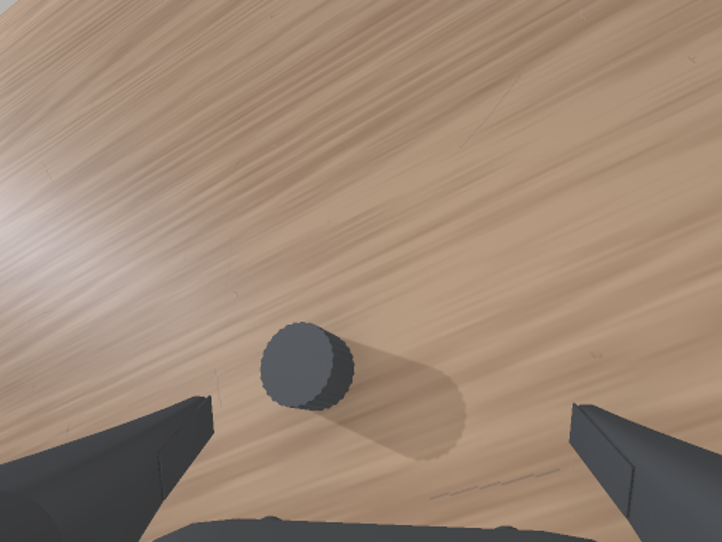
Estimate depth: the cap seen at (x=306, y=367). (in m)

approx. 0.149 meters

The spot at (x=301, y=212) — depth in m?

approx. 0.207 meters

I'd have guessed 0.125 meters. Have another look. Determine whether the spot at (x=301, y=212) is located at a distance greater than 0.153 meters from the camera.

yes

